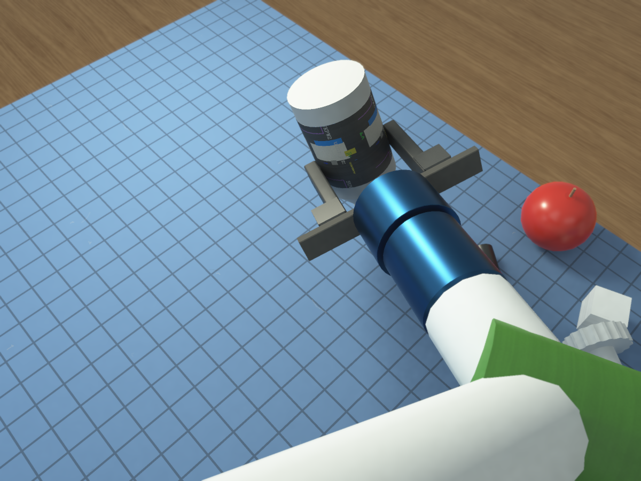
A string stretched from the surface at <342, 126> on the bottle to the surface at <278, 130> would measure 8.6 inches.
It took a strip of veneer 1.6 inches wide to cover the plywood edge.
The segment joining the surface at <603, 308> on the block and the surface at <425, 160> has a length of 7.9 inches.
